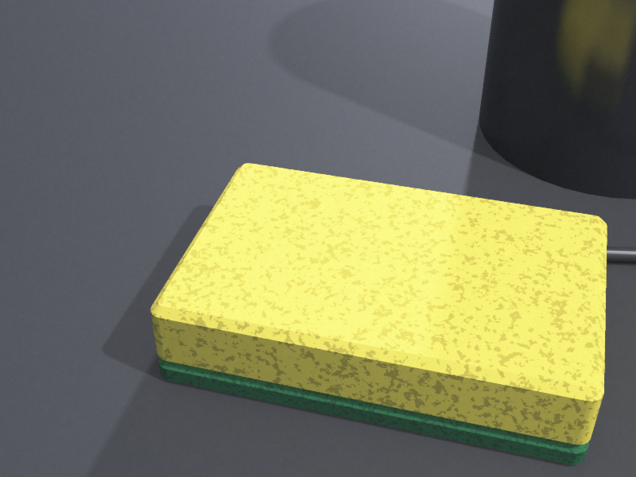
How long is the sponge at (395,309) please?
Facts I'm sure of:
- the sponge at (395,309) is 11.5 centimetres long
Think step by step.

True span = 11.5 cm (from the question)
Answer: 11.5 cm
